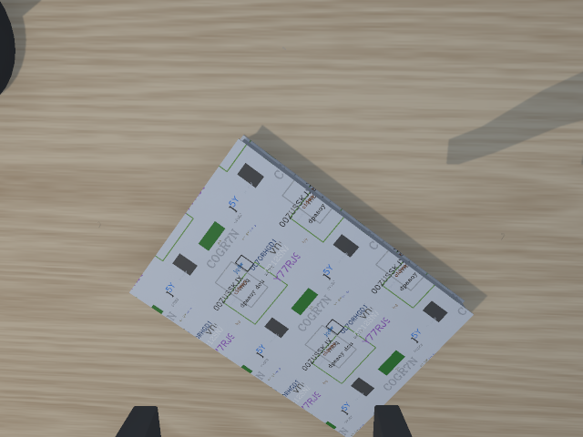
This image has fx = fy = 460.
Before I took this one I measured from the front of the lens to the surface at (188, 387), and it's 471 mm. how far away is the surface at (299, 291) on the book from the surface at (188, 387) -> I get 169 mm.
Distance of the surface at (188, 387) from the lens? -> Depth: 471 mm.
